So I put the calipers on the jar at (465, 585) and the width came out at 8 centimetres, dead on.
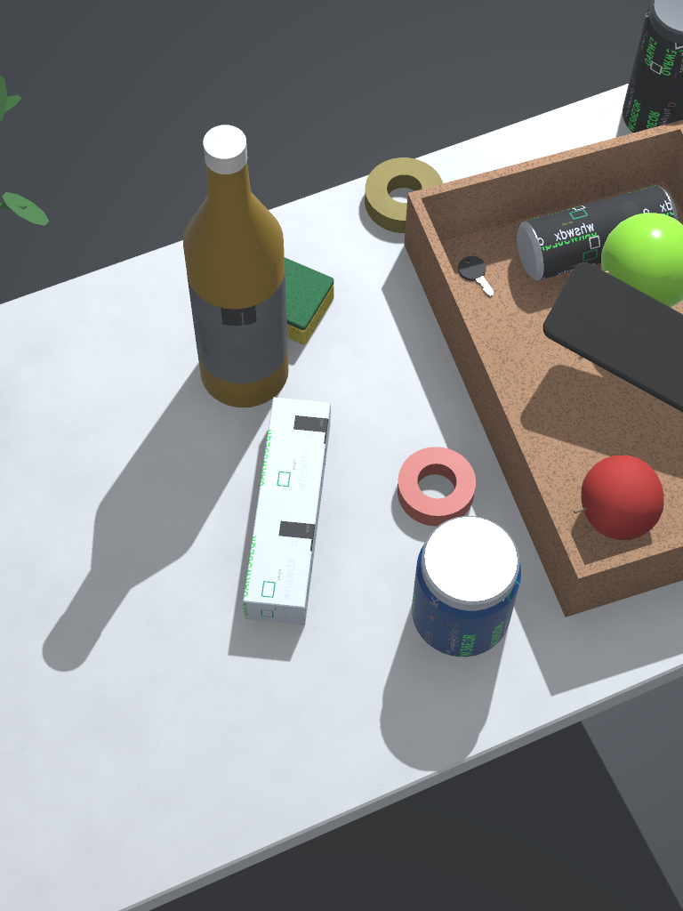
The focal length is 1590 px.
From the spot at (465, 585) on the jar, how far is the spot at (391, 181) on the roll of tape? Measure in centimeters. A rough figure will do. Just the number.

47

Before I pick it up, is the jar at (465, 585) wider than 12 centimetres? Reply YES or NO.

NO.

